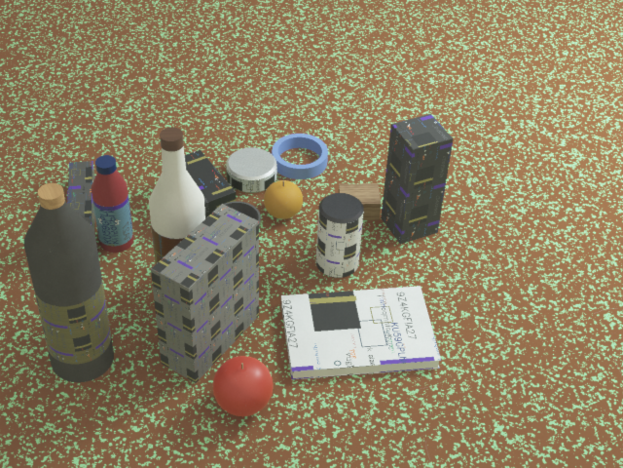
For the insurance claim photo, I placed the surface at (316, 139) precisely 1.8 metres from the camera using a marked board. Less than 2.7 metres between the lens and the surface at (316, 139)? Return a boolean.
True
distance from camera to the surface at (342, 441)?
1.36 metres.
